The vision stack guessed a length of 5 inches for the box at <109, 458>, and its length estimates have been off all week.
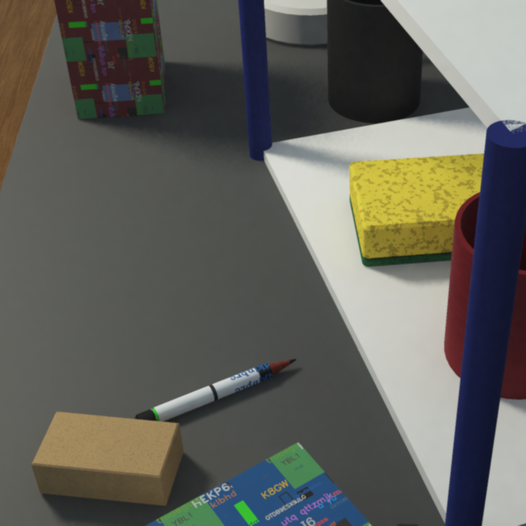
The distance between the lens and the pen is 21 inches.
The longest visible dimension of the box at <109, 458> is 3 inches.
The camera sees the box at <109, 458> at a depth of 19 inches.
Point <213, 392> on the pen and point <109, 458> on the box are 3 inches apart.
